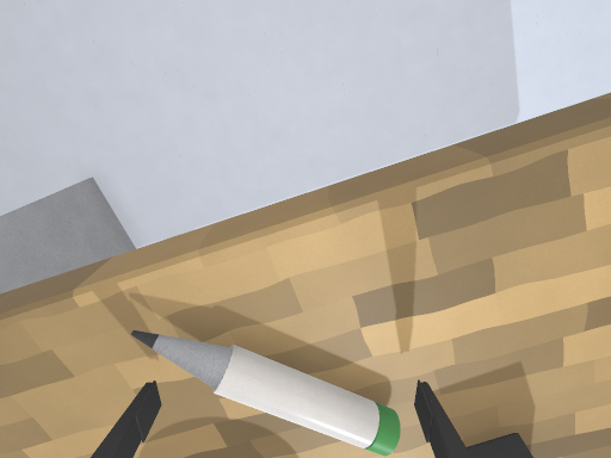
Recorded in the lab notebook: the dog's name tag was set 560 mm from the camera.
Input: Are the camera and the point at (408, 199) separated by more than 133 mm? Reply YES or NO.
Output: NO
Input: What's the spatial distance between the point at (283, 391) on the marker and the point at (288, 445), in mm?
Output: A string stretched from the point at (283, 391) on the marker to the point at (288, 445) would measure 56 mm.
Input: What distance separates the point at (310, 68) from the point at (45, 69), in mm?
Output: Taking depth into account, the point at (310, 68) and the point at (45, 69) are 631 mm apart.
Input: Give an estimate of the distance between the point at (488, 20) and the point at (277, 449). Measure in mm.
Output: The vector from the point at (488, 20) to the point at (277, 449) has a length of 940 mm.
